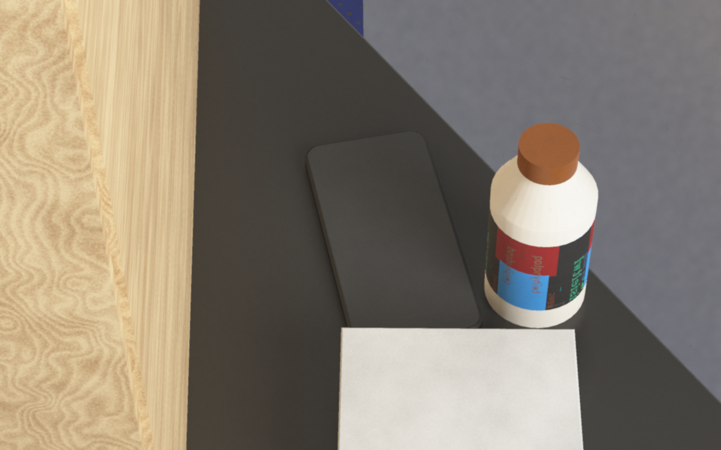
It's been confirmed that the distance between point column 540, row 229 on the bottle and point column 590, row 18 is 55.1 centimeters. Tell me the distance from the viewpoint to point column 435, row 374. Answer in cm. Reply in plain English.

It's 89.9 centimeters away.

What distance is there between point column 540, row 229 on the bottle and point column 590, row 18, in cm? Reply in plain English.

I get 55.1 centimeters.

